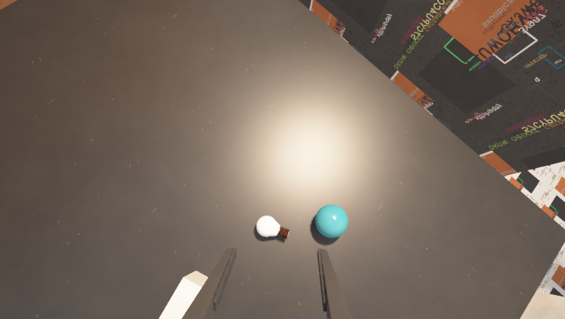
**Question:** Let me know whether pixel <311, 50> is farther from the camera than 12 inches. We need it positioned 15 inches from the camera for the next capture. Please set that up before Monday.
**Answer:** yes

